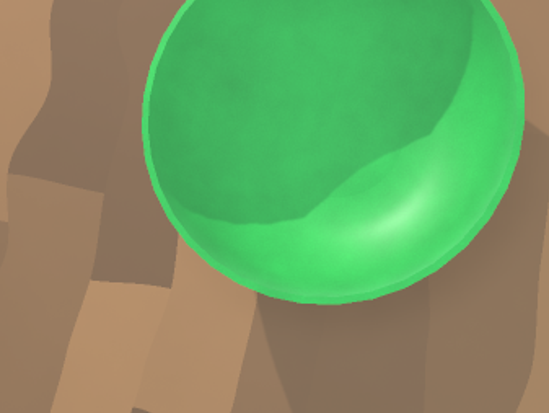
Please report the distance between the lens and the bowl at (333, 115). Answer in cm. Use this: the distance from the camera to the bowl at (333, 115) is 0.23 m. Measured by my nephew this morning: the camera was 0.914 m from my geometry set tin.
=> 23 cm
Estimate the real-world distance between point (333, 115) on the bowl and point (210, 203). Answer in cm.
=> 5.7 cm
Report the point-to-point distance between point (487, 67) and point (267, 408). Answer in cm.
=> 14.4 cm
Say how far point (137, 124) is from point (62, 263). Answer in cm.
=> 6.3 cm
